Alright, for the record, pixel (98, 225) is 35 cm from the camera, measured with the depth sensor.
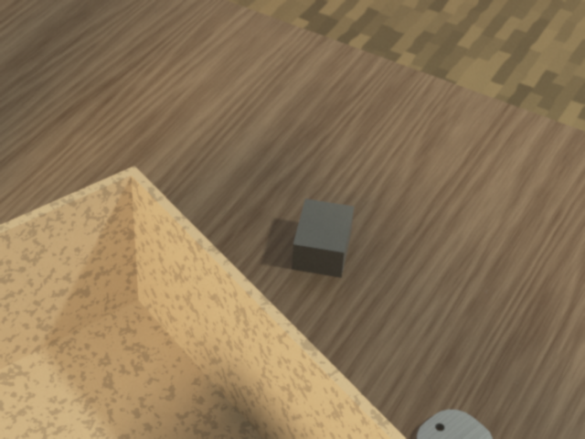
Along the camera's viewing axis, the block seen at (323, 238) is 39 cm out.
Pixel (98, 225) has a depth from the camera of 35 cm.
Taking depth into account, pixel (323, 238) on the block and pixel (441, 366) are 6 cm apart.
